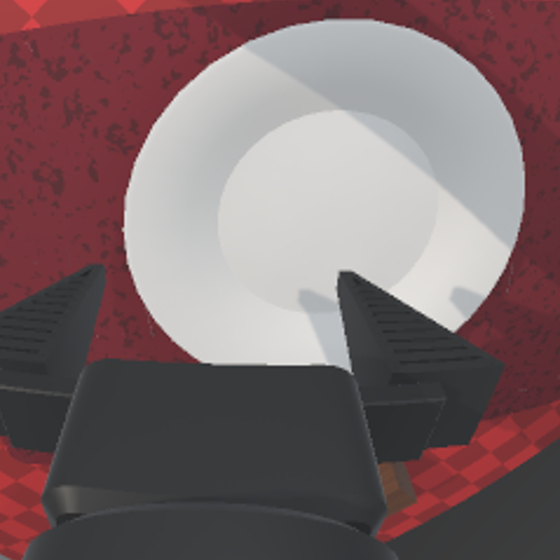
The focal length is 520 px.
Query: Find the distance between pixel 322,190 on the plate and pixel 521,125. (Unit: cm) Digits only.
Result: 10.7
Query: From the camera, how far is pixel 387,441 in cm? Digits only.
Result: 12
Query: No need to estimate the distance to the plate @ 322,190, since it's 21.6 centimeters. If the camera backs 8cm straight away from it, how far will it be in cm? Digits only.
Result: 29.6
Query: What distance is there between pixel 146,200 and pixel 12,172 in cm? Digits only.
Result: 6.2
